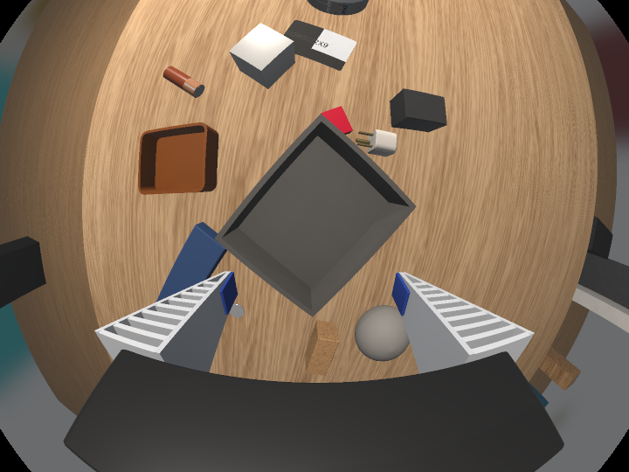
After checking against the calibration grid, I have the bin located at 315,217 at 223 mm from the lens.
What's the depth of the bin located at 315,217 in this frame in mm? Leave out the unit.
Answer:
223
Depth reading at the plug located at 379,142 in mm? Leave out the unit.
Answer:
183
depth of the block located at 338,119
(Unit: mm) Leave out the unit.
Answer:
195
